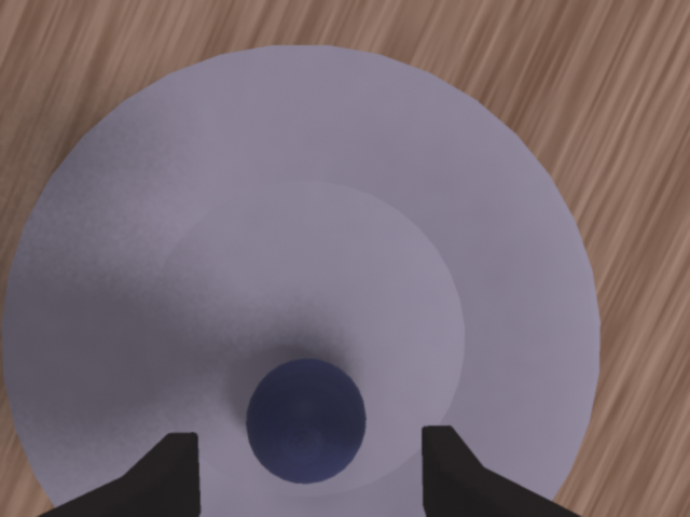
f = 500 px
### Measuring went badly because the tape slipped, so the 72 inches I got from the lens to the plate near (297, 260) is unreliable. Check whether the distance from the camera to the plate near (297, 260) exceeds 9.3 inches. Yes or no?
no

